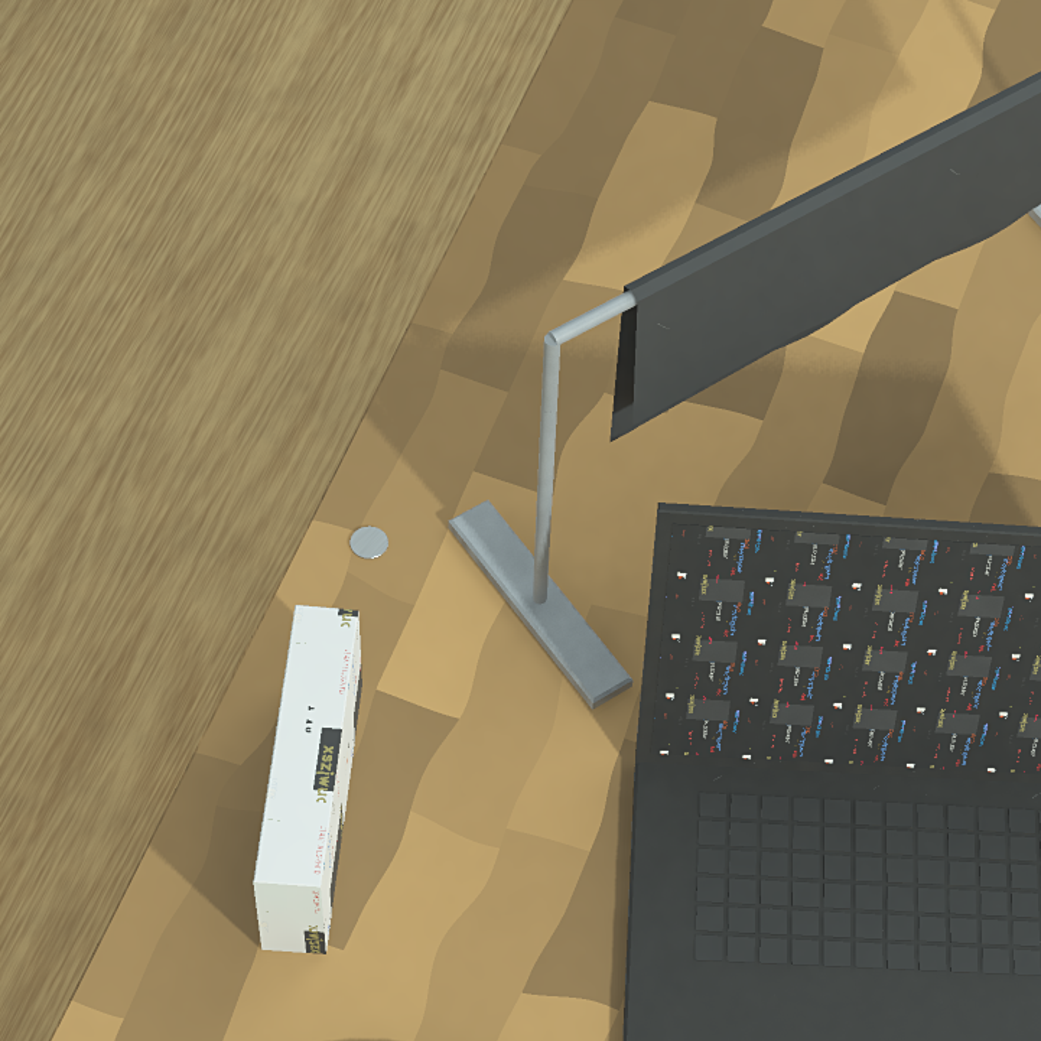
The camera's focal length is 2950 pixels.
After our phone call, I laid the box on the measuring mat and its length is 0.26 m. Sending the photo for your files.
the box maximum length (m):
0.26
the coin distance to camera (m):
2.41
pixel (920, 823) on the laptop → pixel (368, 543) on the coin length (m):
0.51
